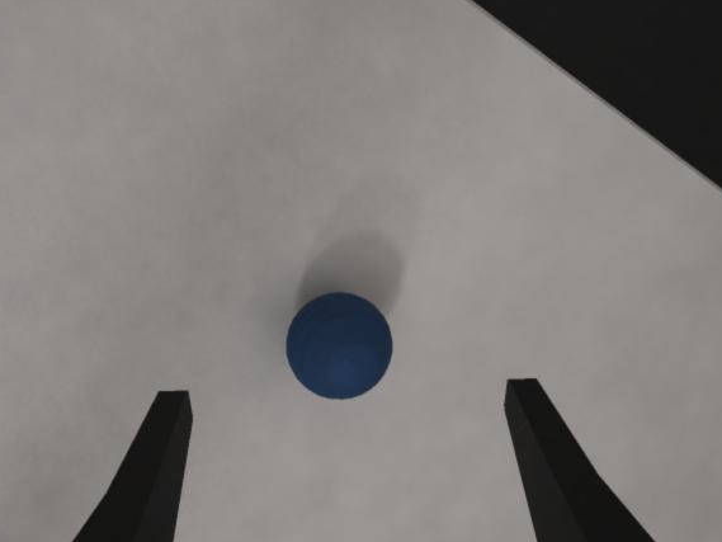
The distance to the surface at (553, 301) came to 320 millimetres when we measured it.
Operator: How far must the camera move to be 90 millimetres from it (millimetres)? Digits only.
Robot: 230
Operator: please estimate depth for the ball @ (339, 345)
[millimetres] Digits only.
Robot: 251
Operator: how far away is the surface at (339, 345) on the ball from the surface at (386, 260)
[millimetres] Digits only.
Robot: 52
